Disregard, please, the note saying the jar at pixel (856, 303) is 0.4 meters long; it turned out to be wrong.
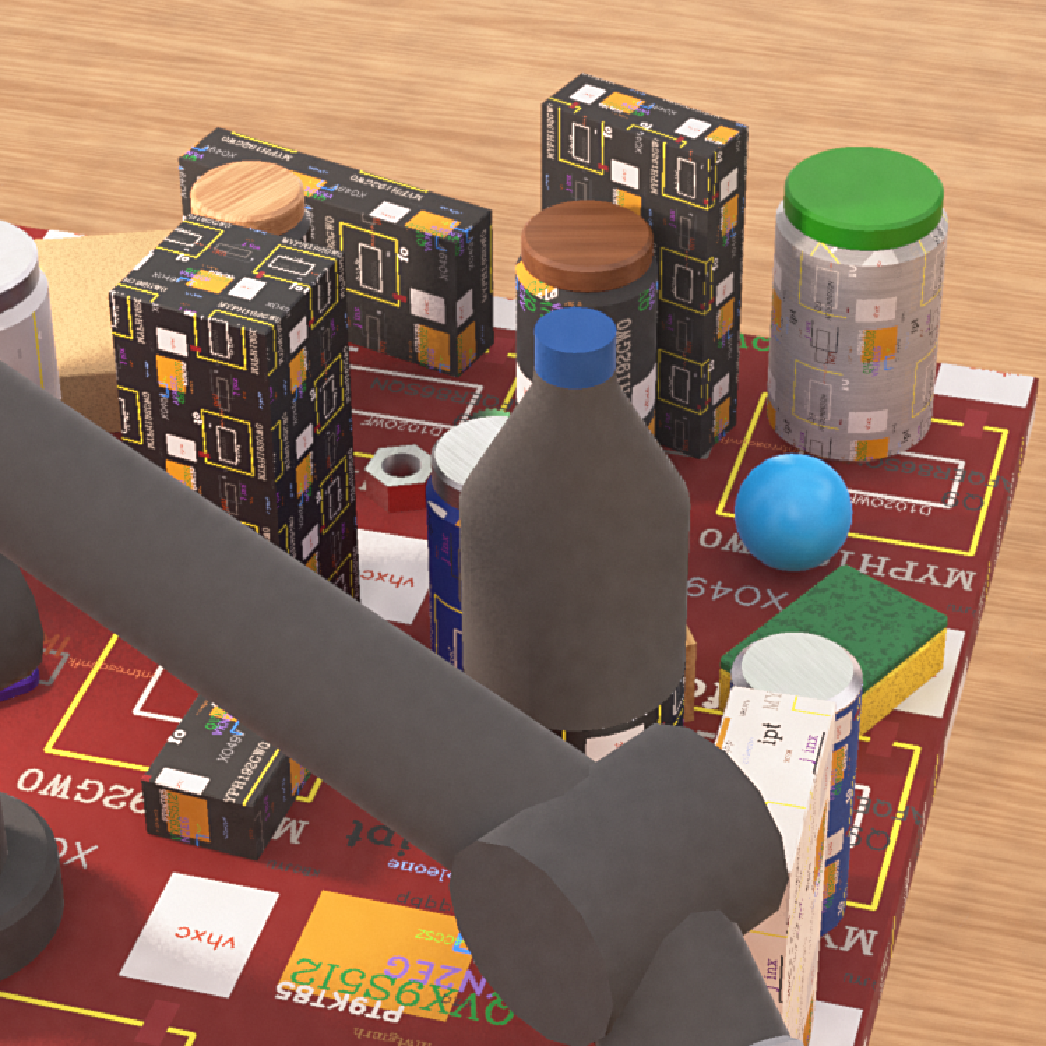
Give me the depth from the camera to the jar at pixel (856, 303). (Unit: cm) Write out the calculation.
Real span ~ 15.9 cm
Edges: (849, 463), (865, 147)
Span in the image = sqrt((865 - 849)**2 + (463 - 147)**2) = 316 px
Focal length ~ 3180 px
Depth = focal length * real span / span in the image = 3180 * 15.9 / 316 = 160.0 cm
